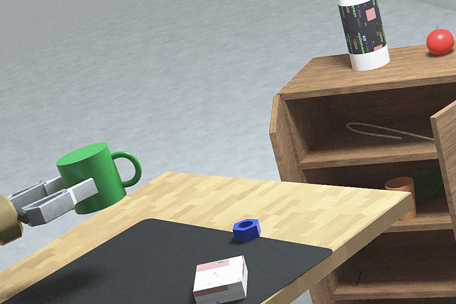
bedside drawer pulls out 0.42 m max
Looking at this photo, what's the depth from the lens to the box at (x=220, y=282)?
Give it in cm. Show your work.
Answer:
Actual size ≈ 7.7 cm
Opposite edges: (193, 287), (247, 276)
Size in the image = √((247 − 193)² + (287 − 276)²) = 55 px
Focal length ≈ 1330 px
Depth = focal length × actual size / size in the image = 1330 × 7.7 / 55 = 186.2 cm
